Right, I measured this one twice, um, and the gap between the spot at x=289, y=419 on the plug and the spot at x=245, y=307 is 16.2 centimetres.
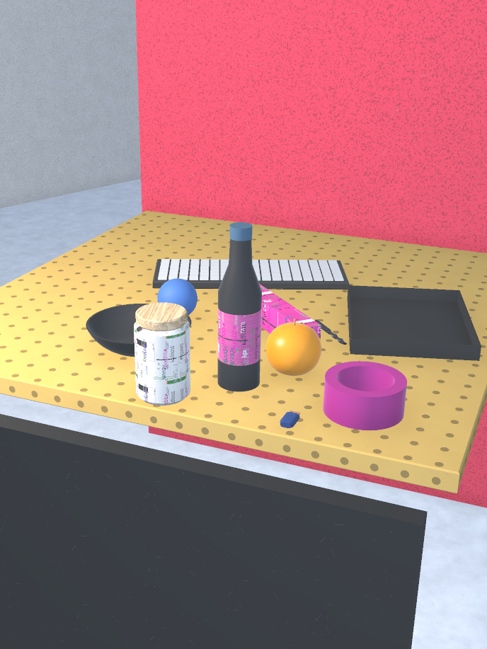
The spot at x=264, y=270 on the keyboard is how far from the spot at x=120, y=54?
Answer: It comes to 332.6 centimetres.
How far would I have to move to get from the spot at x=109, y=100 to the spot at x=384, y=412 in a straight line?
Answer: I get 386.6 centimetres.
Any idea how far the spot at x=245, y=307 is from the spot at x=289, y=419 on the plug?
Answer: Straight line: 16.2 centimetres.
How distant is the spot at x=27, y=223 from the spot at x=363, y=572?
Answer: It comes to 365.1 centimetres.
